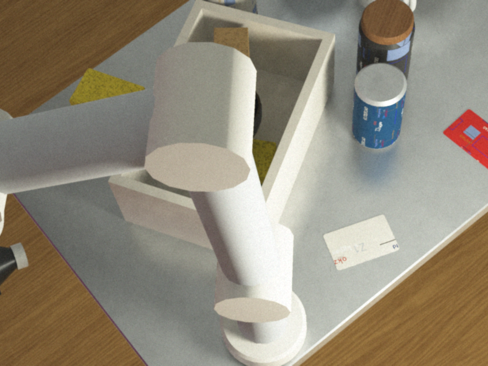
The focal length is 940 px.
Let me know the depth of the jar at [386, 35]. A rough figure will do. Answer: 122 cm
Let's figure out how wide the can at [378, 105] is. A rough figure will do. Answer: 6 cm
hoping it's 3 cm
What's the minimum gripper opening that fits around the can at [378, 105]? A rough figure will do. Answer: 6 cm
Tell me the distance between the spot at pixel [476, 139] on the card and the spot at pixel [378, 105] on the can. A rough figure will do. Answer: 18 cm
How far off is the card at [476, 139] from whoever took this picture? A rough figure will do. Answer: 129 cm
